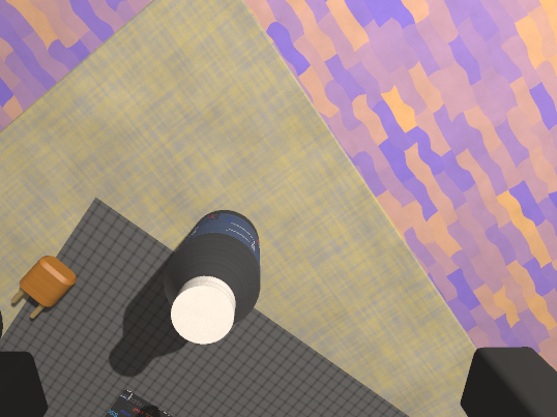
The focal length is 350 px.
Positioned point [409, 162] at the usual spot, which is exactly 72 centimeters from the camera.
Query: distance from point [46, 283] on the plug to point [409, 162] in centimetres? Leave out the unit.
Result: 67
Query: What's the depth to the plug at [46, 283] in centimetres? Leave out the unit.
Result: 20
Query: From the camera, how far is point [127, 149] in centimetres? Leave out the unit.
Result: 20
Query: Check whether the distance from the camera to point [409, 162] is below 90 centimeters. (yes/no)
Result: yes
